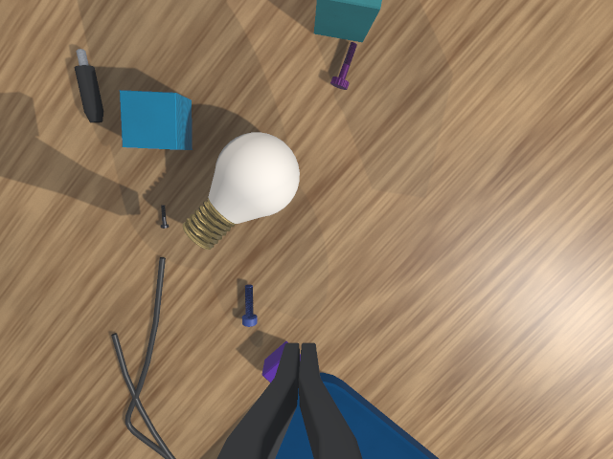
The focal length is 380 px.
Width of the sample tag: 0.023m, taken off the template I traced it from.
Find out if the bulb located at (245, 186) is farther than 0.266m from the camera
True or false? False
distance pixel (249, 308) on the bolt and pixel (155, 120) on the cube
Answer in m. 0.145
